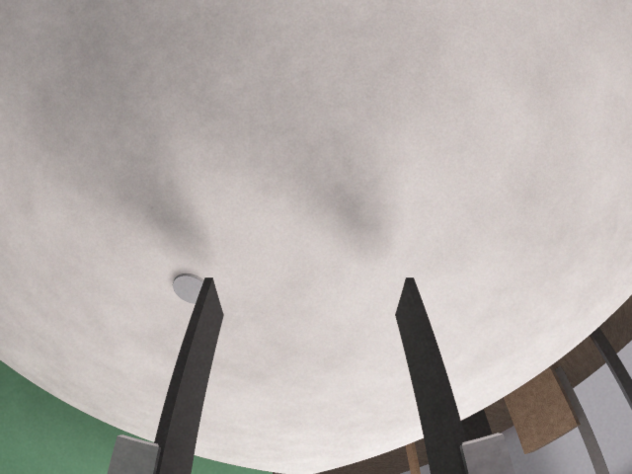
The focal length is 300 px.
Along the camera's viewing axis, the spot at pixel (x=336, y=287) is 14 centimeters out.
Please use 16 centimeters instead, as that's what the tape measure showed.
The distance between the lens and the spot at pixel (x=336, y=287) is 16 centimeters.
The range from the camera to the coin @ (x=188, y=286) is 15 centimeters.
